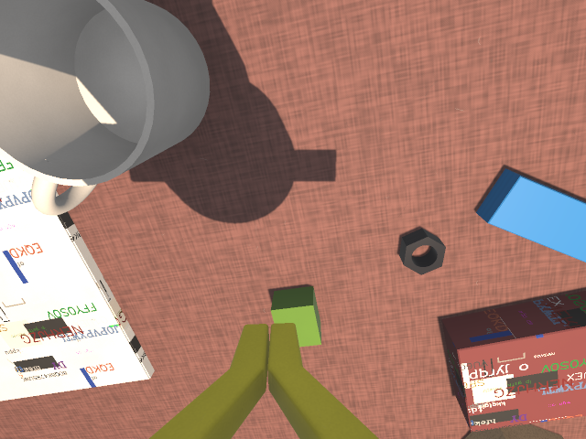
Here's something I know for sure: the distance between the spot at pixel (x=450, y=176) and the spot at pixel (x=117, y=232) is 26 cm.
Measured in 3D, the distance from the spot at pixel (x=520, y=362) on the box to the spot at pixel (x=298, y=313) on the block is 17.3 cm.
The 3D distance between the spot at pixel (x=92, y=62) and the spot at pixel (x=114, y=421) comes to 36 cm.
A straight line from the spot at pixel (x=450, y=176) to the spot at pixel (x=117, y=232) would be 26 cm long.
